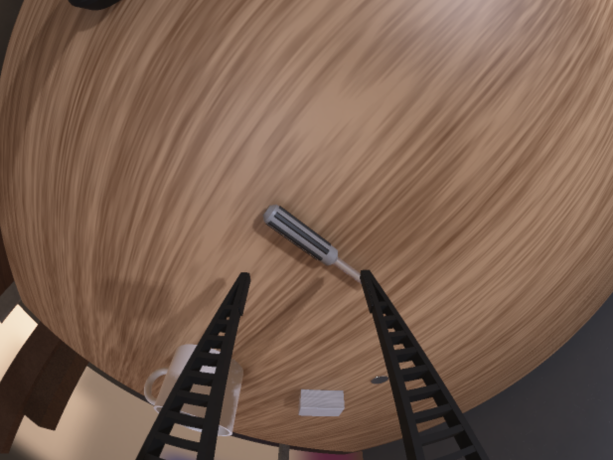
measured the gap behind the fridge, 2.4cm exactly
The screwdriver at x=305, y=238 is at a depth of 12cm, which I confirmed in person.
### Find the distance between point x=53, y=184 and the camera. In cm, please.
approx. 11.5cm

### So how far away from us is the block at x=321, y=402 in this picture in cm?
approx. 21.3cm

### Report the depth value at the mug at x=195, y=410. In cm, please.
approx. 13.8cm

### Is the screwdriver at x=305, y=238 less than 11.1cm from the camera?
no

